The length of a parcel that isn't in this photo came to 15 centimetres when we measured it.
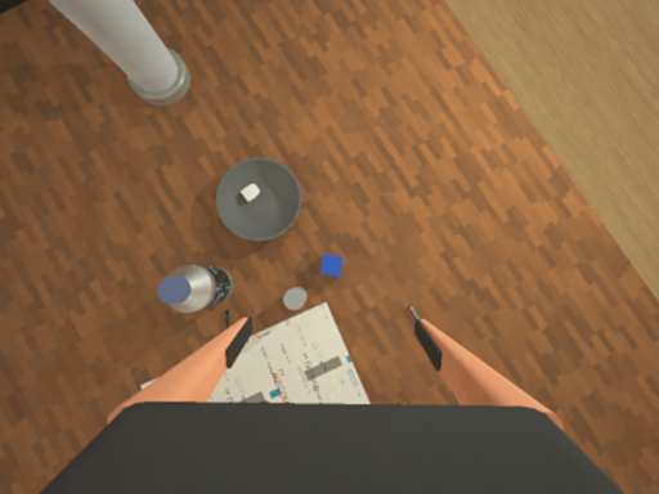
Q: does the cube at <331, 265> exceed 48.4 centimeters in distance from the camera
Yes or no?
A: No.
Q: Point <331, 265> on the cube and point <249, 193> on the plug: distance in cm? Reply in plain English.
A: 16.9 centimeters
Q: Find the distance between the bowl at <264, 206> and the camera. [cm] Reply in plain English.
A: I'd say 43.9 centimeters.
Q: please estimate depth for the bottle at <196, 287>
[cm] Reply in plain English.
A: Roughly 32.7 centimeters from the viewpoint.
